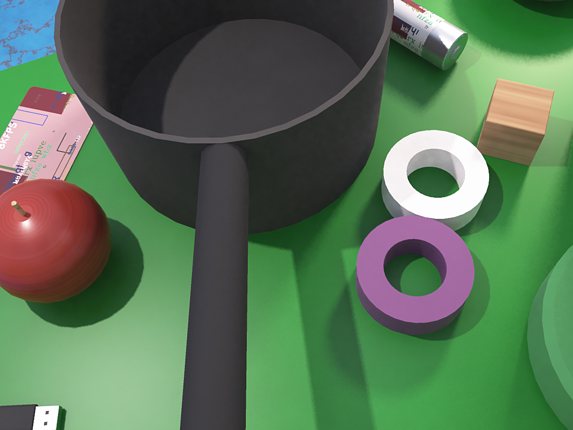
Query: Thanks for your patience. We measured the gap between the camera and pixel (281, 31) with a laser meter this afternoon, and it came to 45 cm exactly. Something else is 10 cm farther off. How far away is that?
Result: 55 cm
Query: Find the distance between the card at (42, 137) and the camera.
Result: 42.5 cm
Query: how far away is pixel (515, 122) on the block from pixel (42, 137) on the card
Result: 29.5 cm
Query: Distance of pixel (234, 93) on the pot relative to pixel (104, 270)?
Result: 14.2 cm
